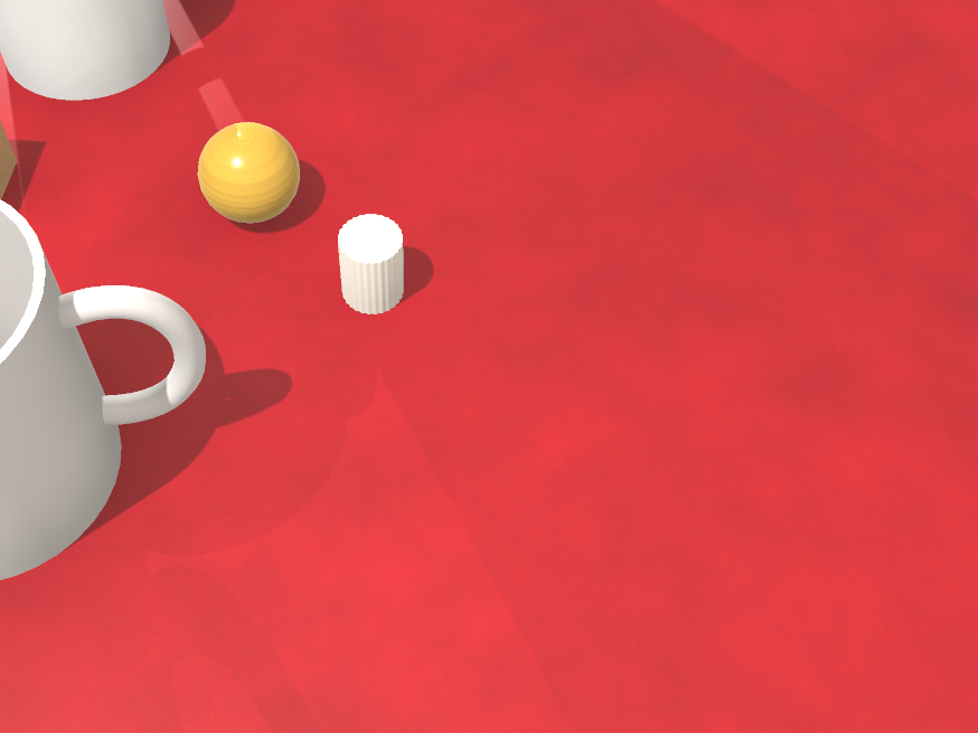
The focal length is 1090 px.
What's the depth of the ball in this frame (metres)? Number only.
0.413
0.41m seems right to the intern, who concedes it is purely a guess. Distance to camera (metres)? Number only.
0.413
